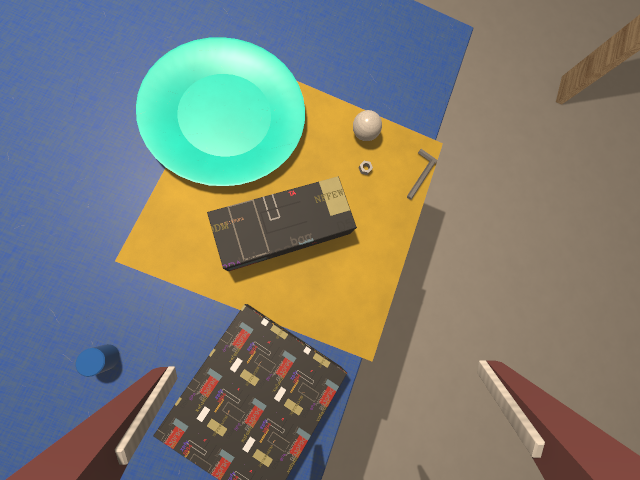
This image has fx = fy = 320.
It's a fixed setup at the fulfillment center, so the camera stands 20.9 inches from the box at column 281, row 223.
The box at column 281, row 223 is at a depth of 20.9 inches.
